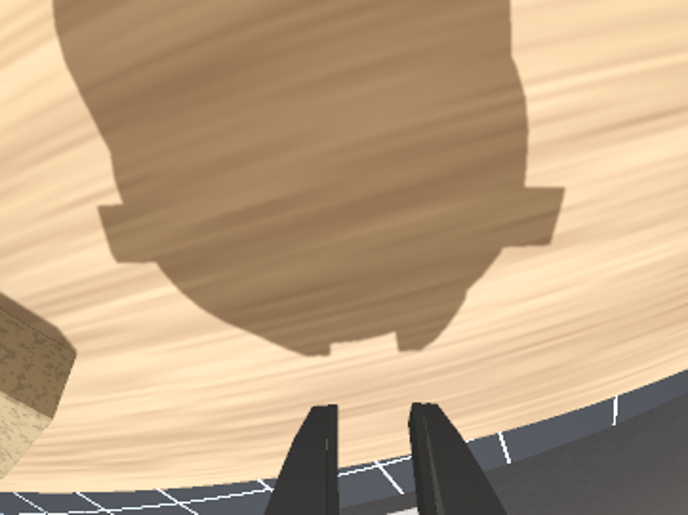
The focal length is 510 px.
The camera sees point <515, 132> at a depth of 0.09 m.
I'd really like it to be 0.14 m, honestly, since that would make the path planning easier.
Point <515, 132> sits 0.09 m from the camera.
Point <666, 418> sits 1.78 m from the camera.
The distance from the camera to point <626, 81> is 0.08 m.
